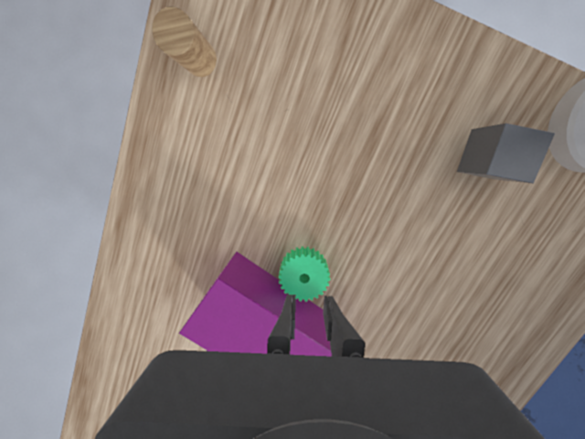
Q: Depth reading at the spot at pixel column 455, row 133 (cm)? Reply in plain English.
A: I'd estimate 23.3 centimetres.
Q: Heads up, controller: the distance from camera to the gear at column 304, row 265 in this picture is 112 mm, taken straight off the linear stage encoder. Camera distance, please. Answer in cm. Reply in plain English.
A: It's 11.2 centimetres, as stated.
